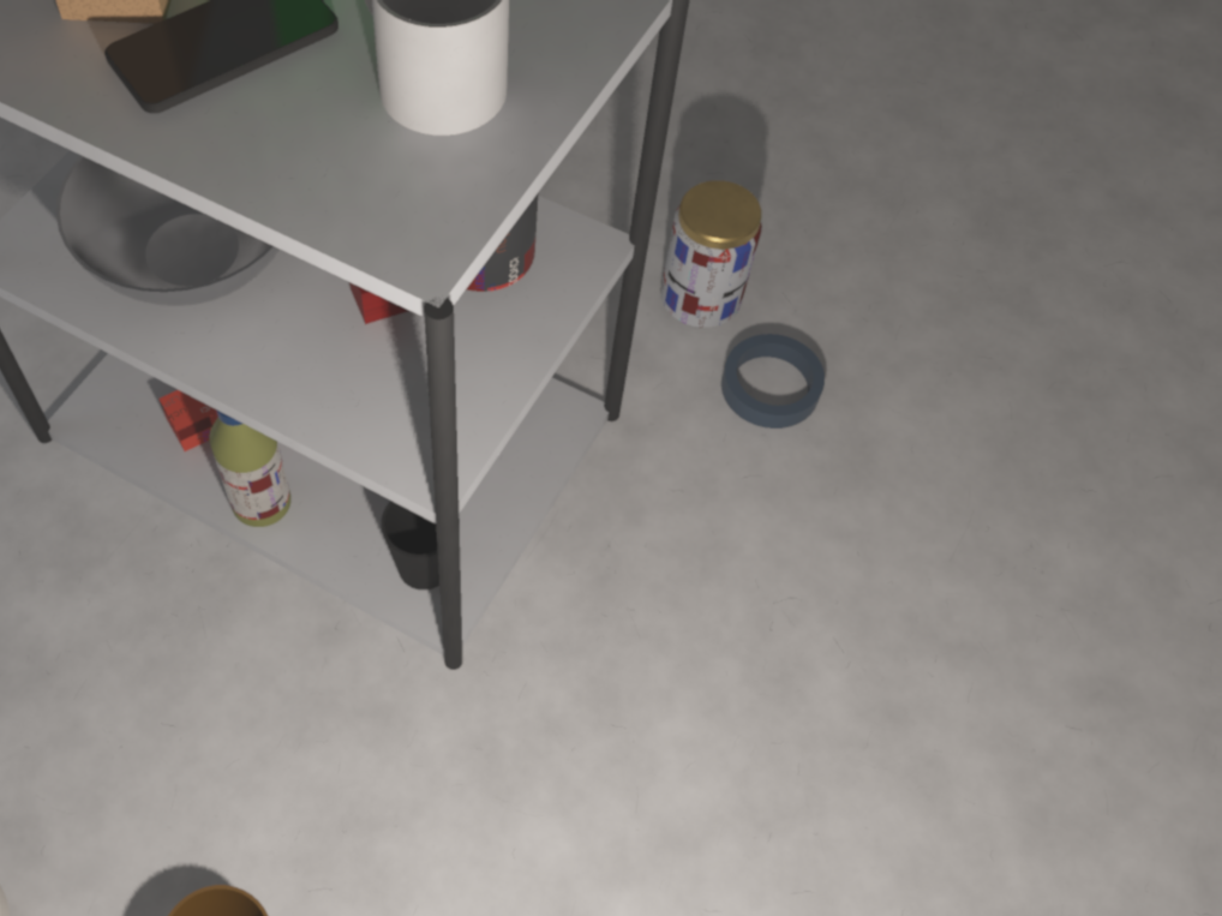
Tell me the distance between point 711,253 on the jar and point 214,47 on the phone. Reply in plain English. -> My estimate is 592 millimeters.
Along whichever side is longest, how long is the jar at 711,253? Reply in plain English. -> I'd put the jar at 711,253 at 150 millimeters.
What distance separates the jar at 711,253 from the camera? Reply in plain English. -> Depth: 1277 millimeters.
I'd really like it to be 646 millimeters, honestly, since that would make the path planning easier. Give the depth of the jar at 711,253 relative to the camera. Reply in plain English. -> Somewhere near 1277 millimeters.
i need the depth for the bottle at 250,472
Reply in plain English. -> The depth is 1165 millimeters.
